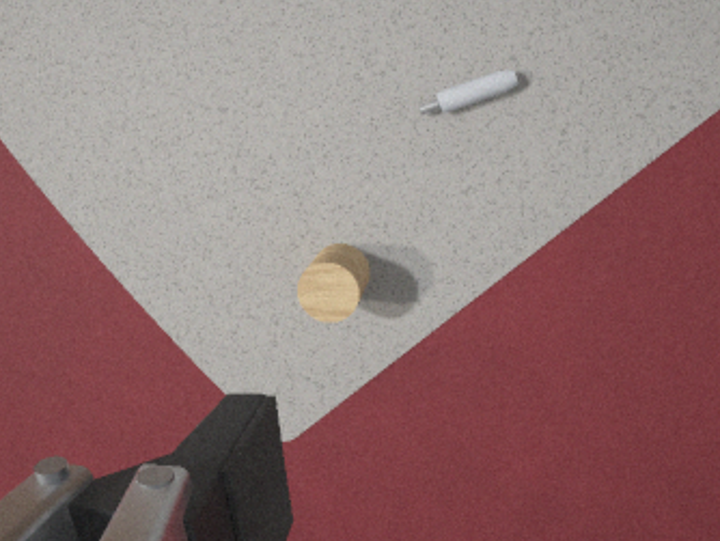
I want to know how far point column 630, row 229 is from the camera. 13.7 inches
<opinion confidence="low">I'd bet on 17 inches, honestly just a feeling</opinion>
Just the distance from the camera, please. 13.7 inches
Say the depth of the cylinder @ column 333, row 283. 13.6 inches
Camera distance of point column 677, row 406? 14.7 inches
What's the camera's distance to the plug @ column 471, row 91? 13 inches
